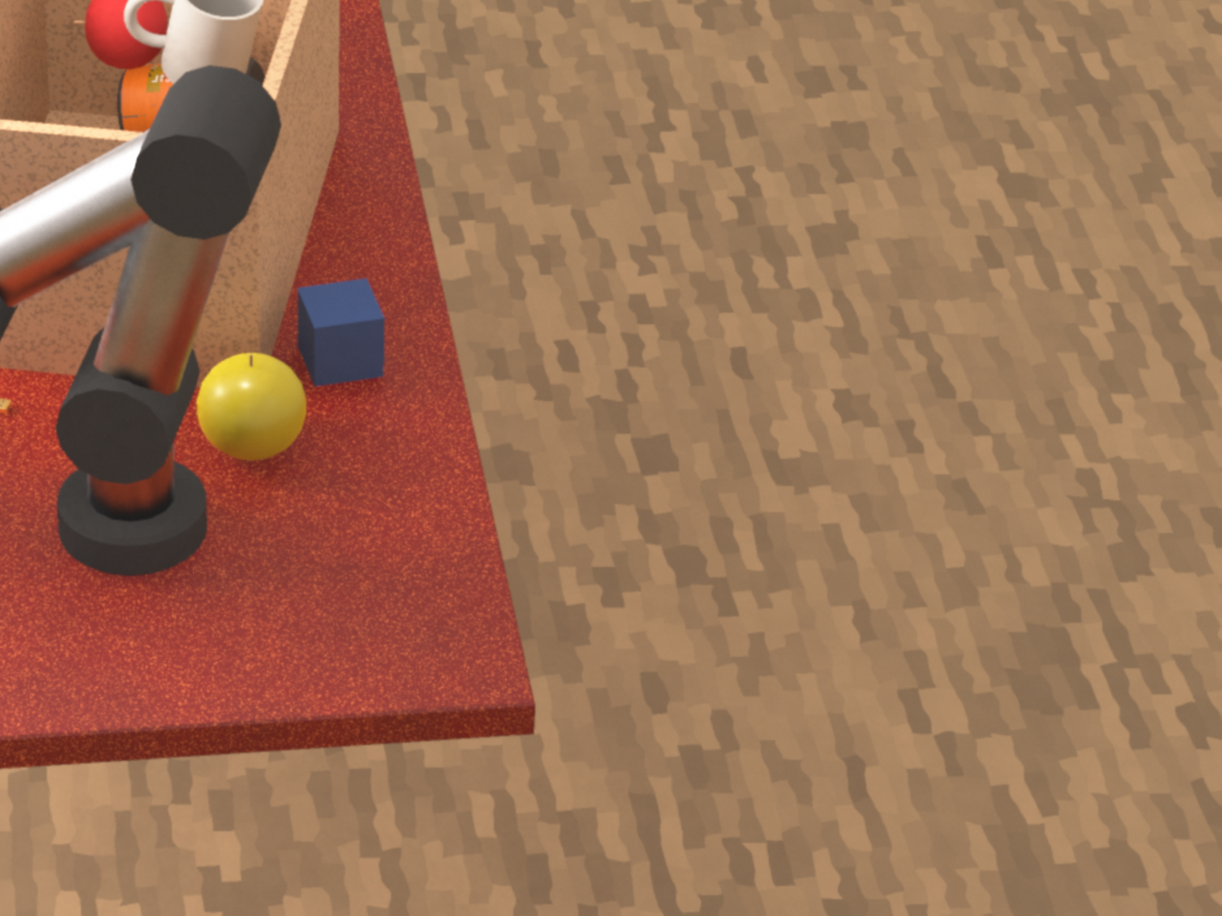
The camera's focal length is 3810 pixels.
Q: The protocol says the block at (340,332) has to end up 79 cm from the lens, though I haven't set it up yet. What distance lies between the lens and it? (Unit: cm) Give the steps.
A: True span: about 6.7 cm
Endpoints: (297, 338), (383, 326)
Span in pixels = sqrt((383 - 297)^2 + (338 - 326)^2) = 87 px
Depth = focal length * true span / span in pixels = 3810 * 6.7 / 87 = 293.4 cm
